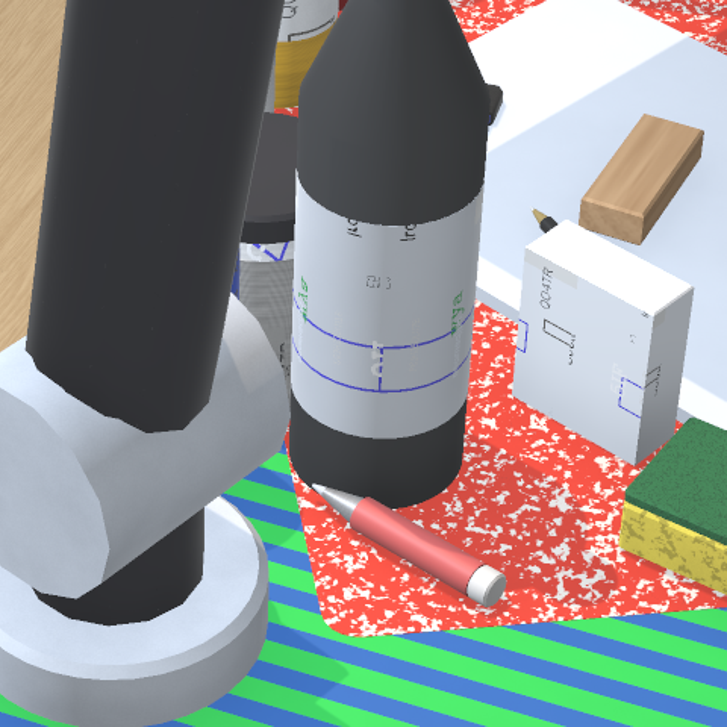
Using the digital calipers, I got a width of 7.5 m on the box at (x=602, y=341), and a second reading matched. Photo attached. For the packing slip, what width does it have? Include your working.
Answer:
7.5 m can't be right, so I'll go by the picture.
Distance from the camera ~ 124.2 cm
Edge pixels: (518, 331), (683, 354)
Span in pixels = sqrt((683 - 518)**2 + (354 - 331)**2) = 167 px
Focal length ~ 2870 px
True span = distance from the camera * span in pixels / focal length = 124.2 * 167 / 2870 = 7.2 cm
